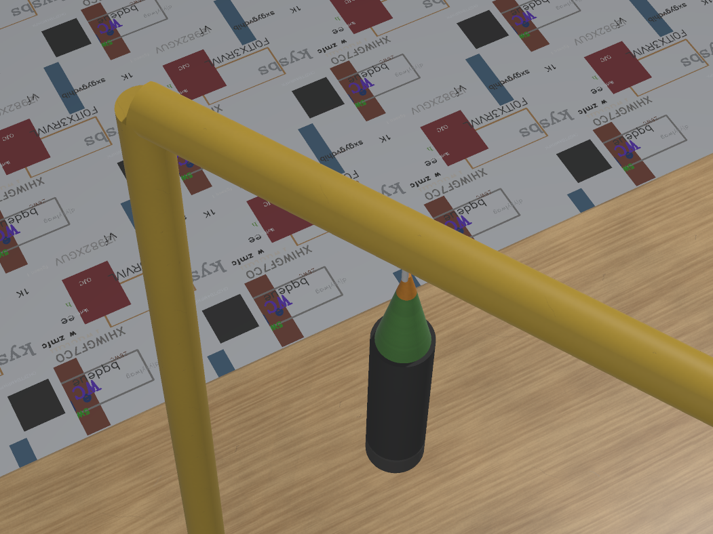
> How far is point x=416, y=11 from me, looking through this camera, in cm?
210.4 centimetres
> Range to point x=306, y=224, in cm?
192.1 centimetres
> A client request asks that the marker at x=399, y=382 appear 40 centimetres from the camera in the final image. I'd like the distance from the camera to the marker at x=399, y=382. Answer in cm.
39.4 centimetres
